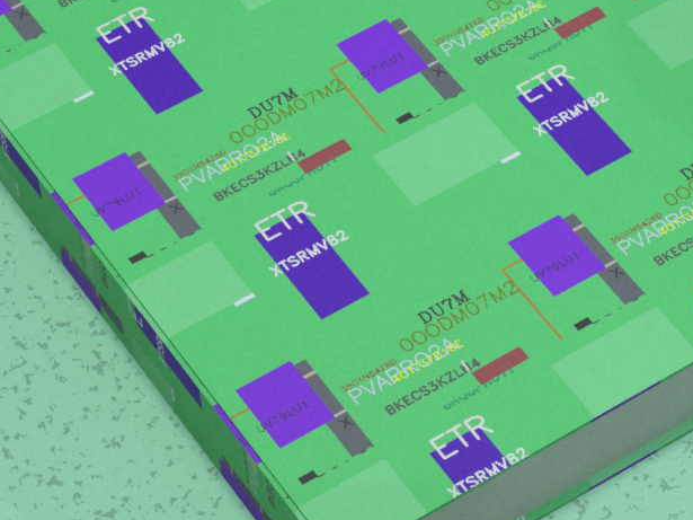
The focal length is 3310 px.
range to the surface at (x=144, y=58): 664 mm
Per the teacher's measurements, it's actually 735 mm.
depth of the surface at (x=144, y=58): 735 mm
